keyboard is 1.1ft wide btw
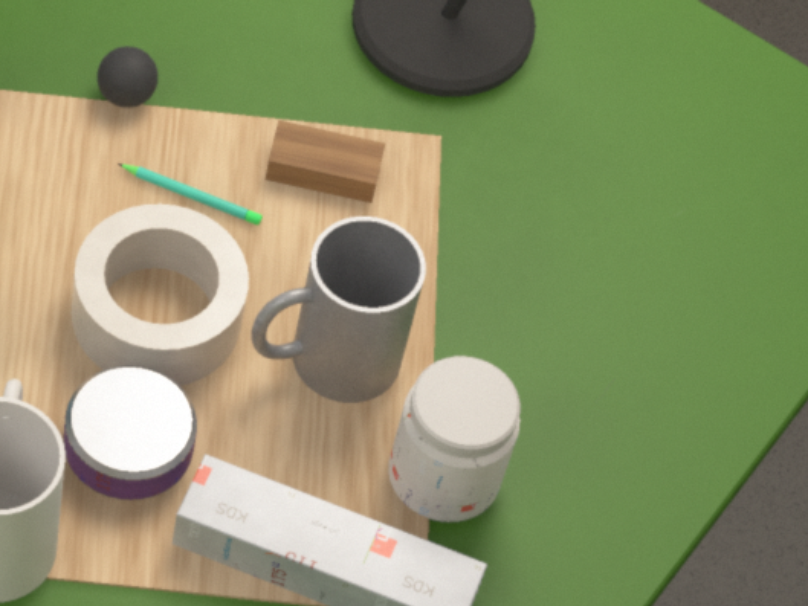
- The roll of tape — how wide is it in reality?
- roughly 0.4ft
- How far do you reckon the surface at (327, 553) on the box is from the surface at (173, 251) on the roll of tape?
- roughly 0.8ft
